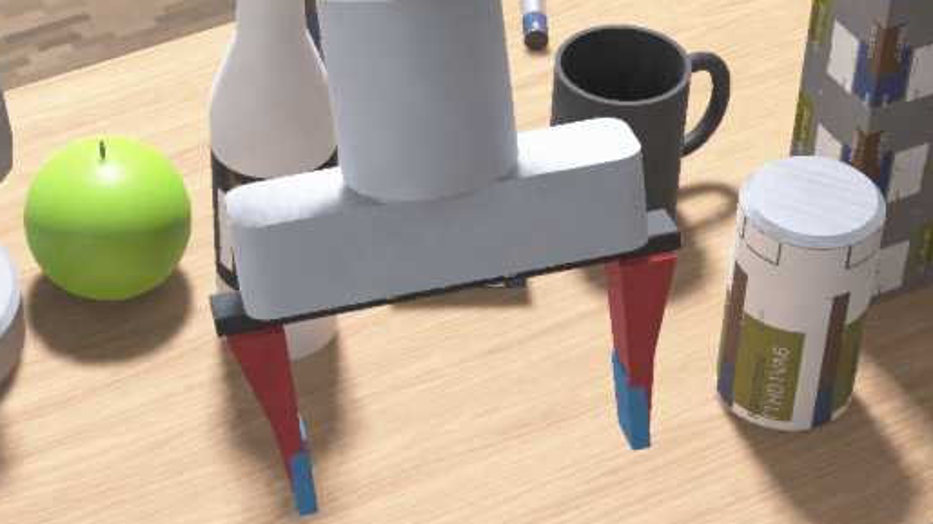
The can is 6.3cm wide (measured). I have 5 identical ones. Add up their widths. 31.5cm
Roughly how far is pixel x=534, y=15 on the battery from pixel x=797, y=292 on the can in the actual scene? Approx. 34.9cm
